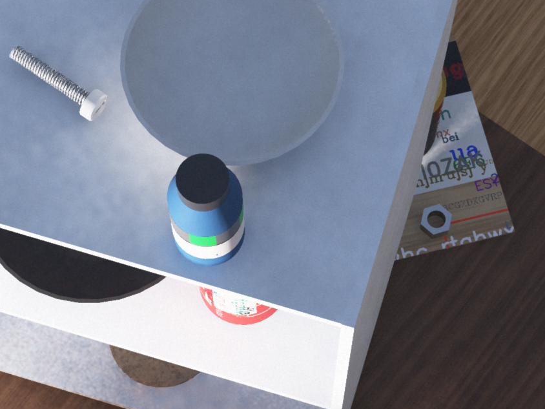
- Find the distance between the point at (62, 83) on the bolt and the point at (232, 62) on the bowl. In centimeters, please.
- The distance is about 10.6 cm.
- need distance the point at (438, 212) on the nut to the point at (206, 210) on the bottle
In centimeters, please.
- Around 59.8 cm.
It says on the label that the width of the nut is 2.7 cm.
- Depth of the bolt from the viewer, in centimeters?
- 112 cm from the camera.
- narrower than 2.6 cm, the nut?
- No.
